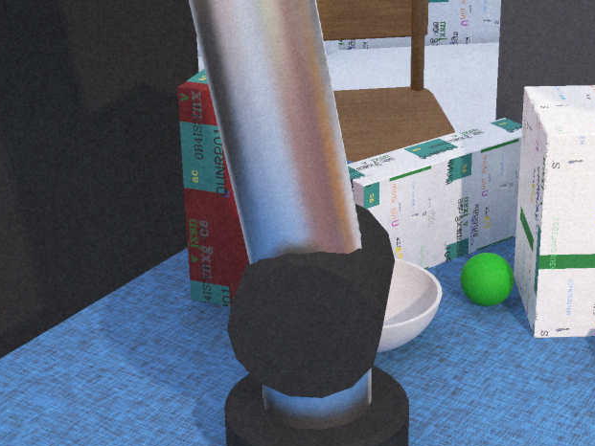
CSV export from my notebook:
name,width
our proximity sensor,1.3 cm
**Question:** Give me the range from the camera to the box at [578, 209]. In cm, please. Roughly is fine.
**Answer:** 89

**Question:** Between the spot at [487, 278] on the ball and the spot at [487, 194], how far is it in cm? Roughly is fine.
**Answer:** 11

